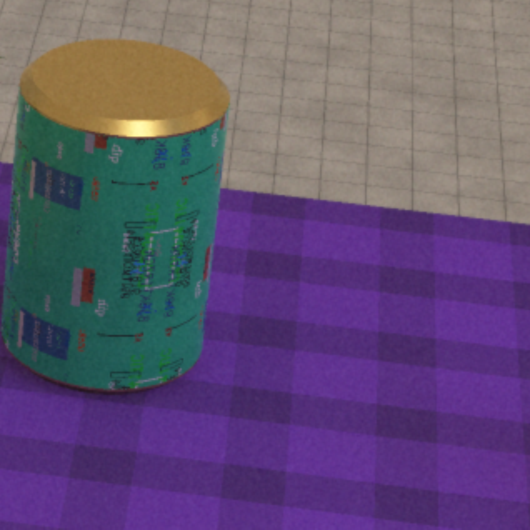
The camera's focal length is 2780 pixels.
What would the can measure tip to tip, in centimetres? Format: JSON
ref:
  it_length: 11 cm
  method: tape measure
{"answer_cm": 11}
